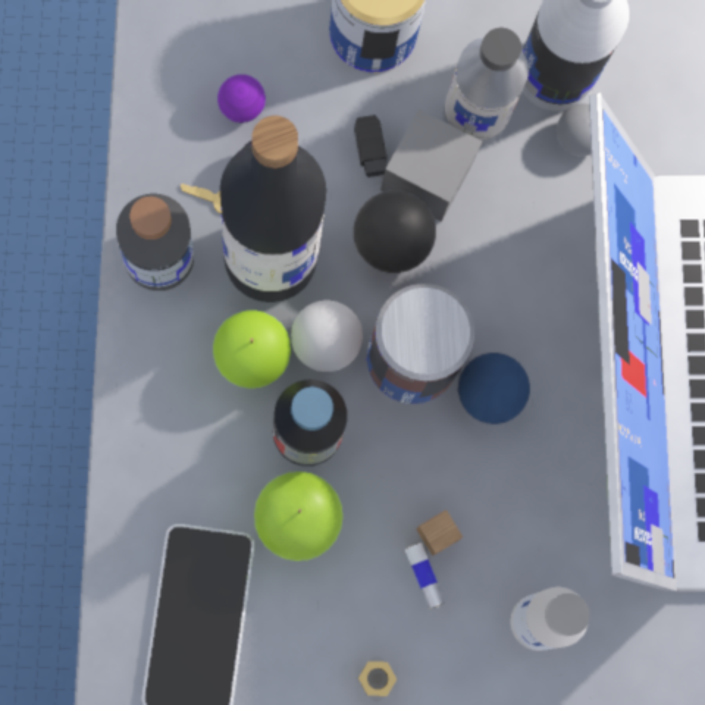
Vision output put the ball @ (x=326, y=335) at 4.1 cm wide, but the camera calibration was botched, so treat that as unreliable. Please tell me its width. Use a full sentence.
The ball @ (x=326, y=335) has a width of 5.5 cm.
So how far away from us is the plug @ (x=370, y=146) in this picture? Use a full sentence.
The plug @ (x=370, y=146) sits 137.6 cm from the camera.
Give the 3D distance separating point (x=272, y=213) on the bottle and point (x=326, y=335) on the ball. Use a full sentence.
The Euclidean distance from point (x=272, y=213) on the bottle to point (x=326, y=335) on the ball measures 17.2 cm.
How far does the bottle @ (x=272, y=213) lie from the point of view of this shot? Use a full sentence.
The distance from the camera to the bottle @ (x=272, y=213) is 115.9 cm.
